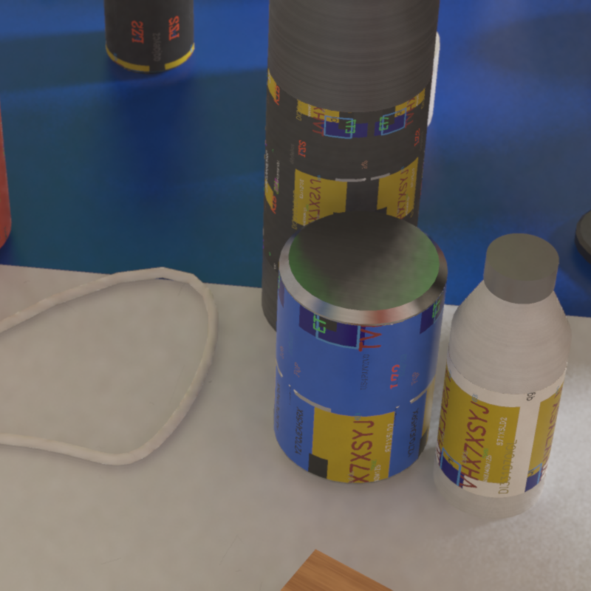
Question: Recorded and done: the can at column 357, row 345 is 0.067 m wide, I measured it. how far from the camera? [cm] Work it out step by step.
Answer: Actual size ≈ 6.7 cm, as given
Endpoints: (276, 344), (438, 350)
Size in the image = √((438 - 276)² + (350 - 344)²) = 162 px
Focal length ≈ 1810 px
Depth = focal length × actual size / size in the image = 1810 × 6.7 / 162 = 74.9 cm
